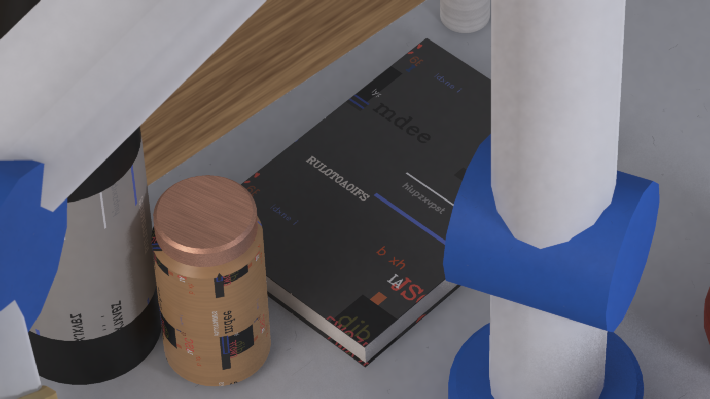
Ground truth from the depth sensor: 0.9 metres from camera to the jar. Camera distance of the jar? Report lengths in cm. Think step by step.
Depth = 90.0 cm, as given
No estimate is needed, so the answer is 90.0 cm.
